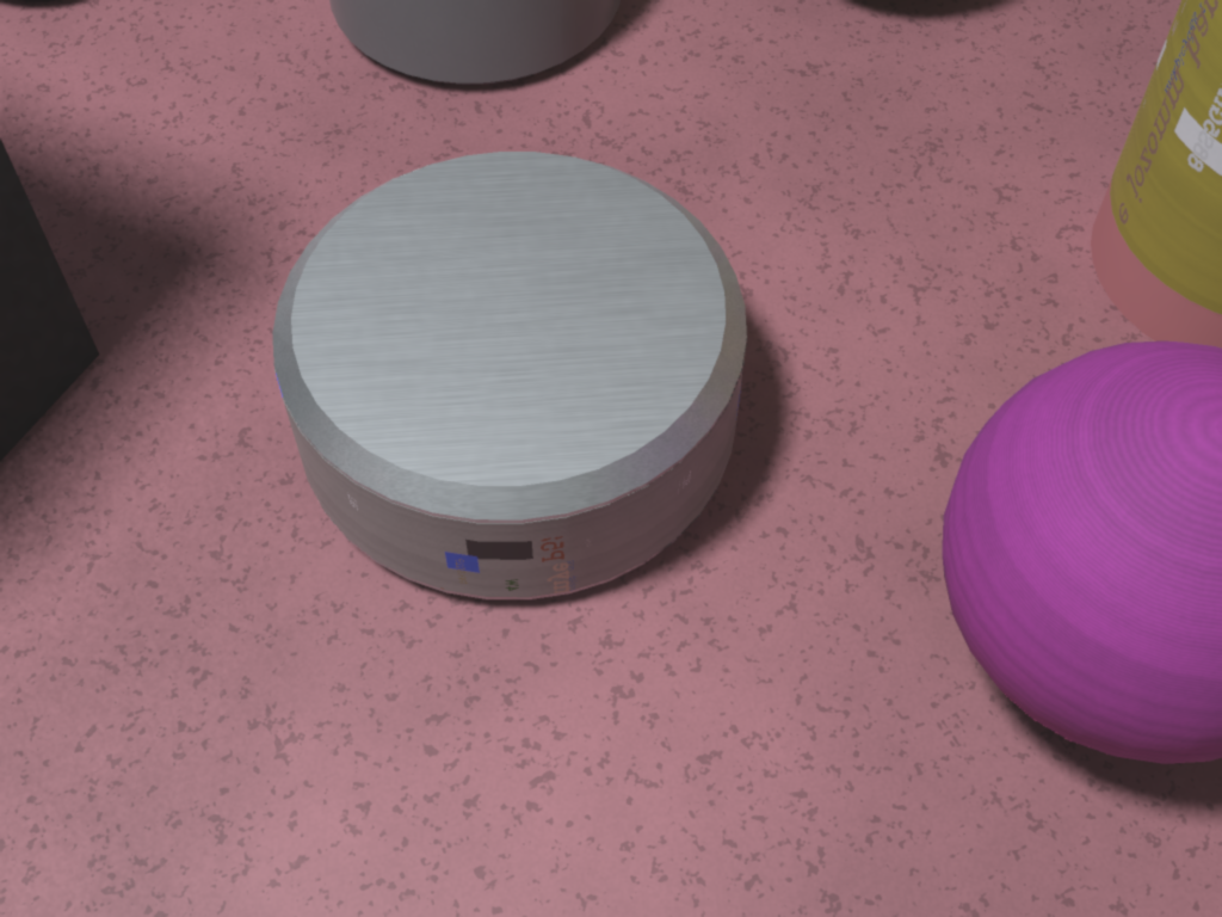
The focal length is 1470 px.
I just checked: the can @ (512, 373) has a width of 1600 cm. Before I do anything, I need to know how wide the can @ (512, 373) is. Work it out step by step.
1600 cm can't be right, so I'll go by the picture.
Depth ≈ 25.6 cm
Opposite edges: (276, 375), (741, 375)
Apparent span = 741 - 276 = 465 px
True span = depth × apparent span / focal length = 25.6 × 465 / 1470 = 8.1 cm
